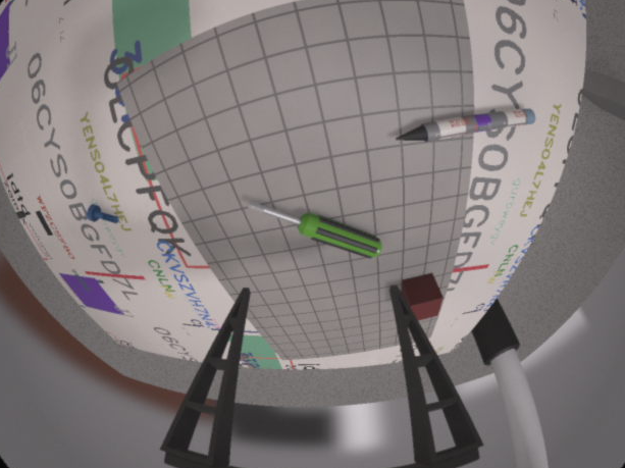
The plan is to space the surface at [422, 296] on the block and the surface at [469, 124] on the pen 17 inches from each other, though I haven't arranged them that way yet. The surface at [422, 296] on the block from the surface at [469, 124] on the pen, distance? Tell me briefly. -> Looks like 5.3 inches.
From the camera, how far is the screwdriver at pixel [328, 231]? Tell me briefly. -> The depth is 5.7 inches.
